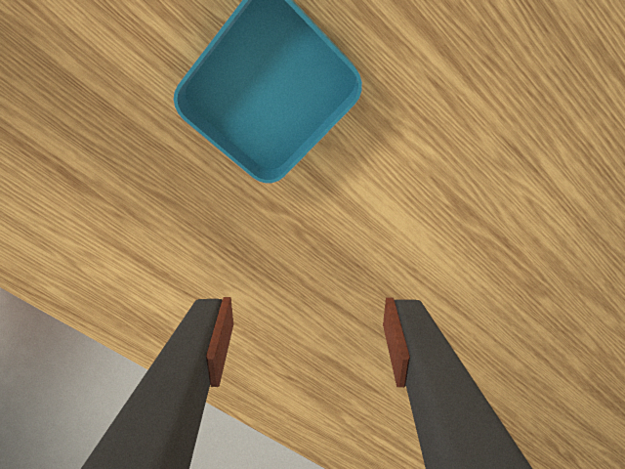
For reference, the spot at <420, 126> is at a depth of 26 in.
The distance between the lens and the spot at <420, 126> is 26 in.
